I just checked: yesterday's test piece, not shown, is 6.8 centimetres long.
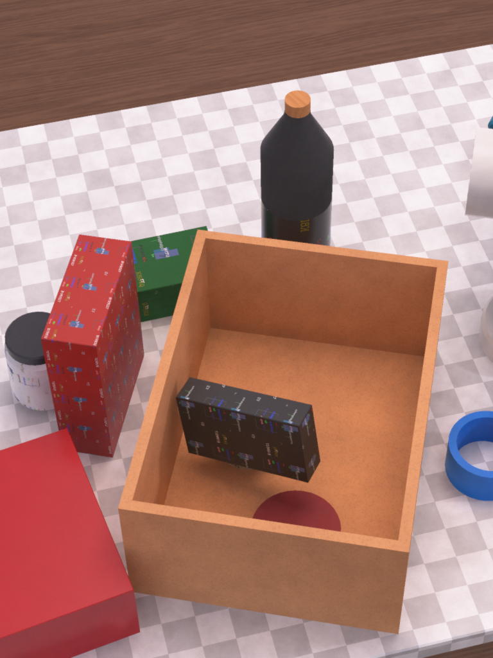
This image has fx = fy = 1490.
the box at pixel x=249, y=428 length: 16 centimetres
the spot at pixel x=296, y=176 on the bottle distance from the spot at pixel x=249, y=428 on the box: 31 centimetres
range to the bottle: 175 centimetres
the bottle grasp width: 9 centimetres
